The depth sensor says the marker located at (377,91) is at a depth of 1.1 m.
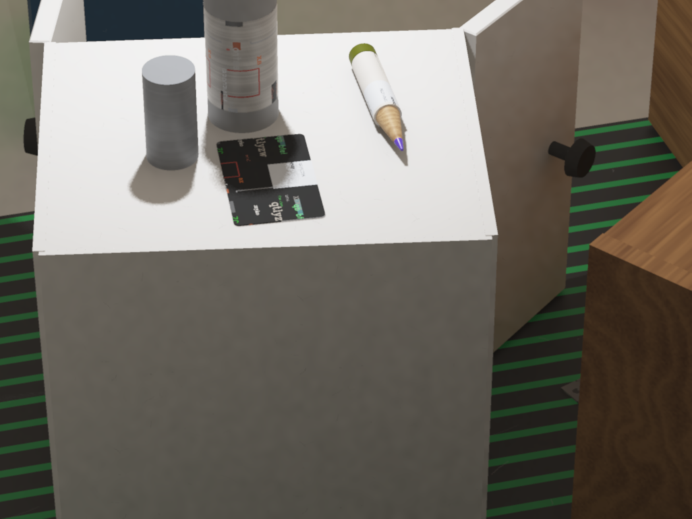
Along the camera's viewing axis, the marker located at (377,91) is 1.1 m out.
